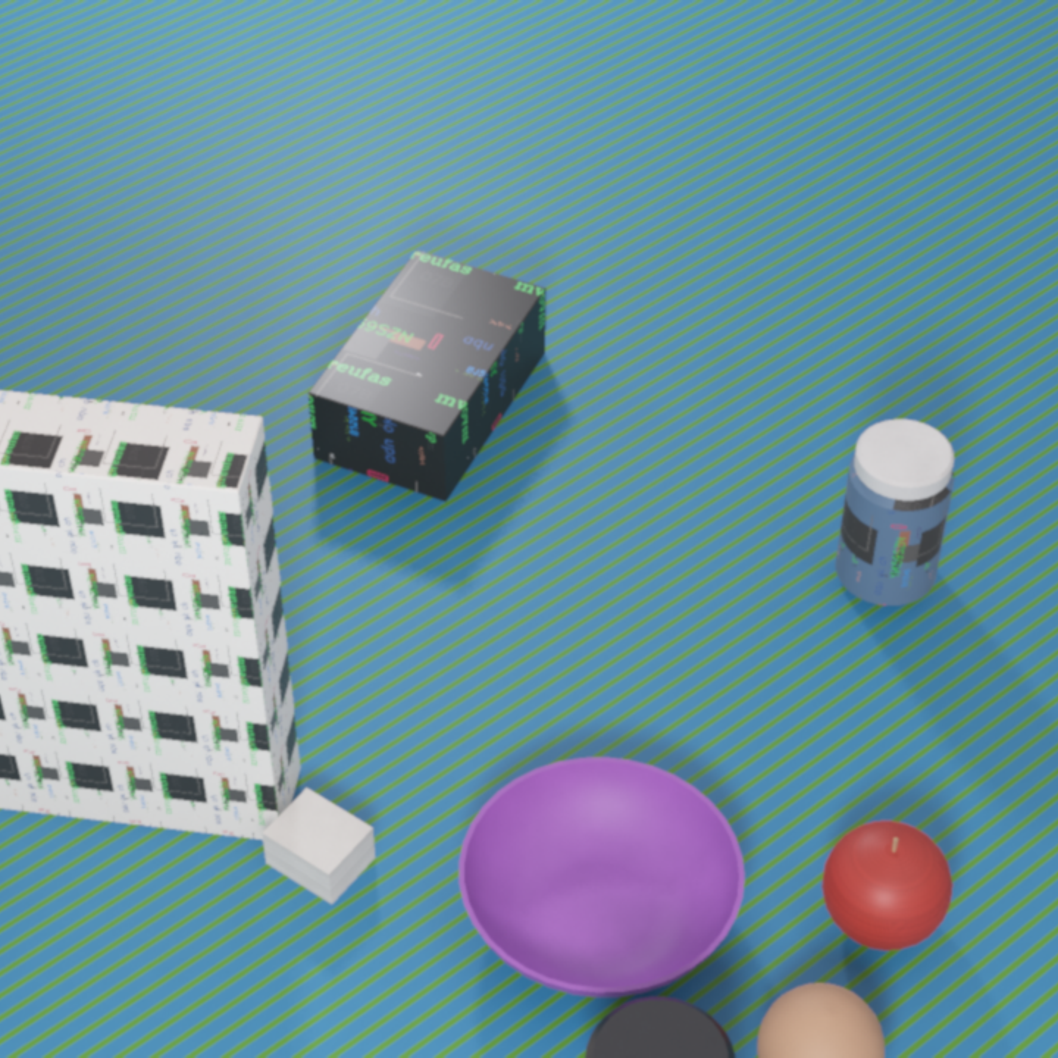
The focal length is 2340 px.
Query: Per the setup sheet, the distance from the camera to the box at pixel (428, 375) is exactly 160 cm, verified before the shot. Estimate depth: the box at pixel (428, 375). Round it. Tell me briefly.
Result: From what you told me, 160 cm.
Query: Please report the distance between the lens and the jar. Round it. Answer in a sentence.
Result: The depth is 147 cm.
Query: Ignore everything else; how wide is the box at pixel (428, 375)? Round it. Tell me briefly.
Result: 12 cm wide.
